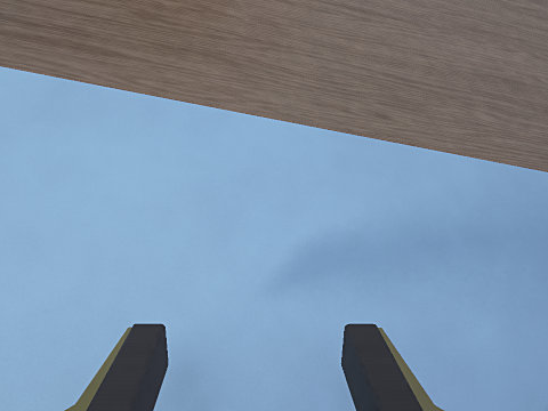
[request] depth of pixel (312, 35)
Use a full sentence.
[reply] The camera is separated from pixel (312, 35) by 1.35 m.
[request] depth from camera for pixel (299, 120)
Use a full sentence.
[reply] The distance between the lens and pixel (299, 120) is 1.104 m.
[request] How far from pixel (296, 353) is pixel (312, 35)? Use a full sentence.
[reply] The distance from pixel (312, 35) to pixel (296, 353) is 1.421 m.
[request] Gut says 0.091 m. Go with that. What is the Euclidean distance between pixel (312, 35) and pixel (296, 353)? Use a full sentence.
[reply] A straight line from pixel (312, 35) to pixel (296, 353) would be 1.421 m long.
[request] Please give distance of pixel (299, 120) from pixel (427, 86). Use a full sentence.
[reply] The direct distance between pixel (299, 120) and pixel (427, 86) works out to 0.595 m.
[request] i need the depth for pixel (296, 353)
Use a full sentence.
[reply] Seen from the camera, pixel (296, 353) lies at a depth of 0.131 m.
